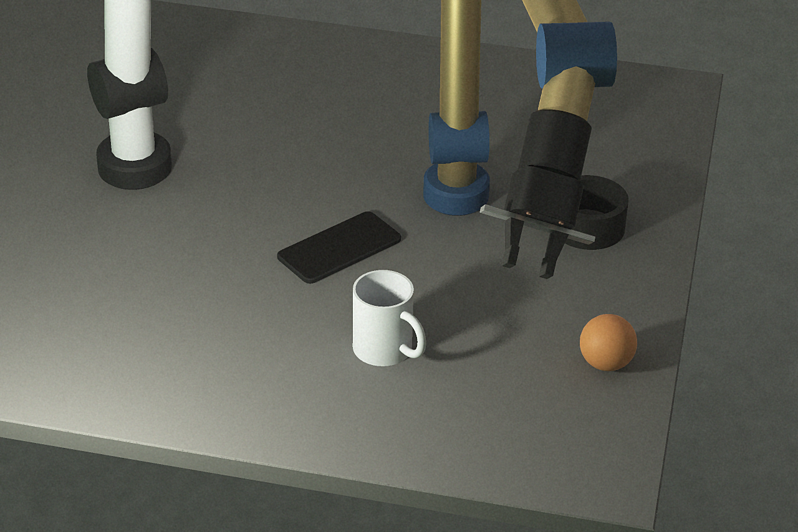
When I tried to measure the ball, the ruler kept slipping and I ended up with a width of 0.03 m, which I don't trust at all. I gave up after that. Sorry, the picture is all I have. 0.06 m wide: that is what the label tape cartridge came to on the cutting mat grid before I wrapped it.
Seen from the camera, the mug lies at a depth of 2.14 m.
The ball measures 0.07 m across.
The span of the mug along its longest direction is 0.11 m.
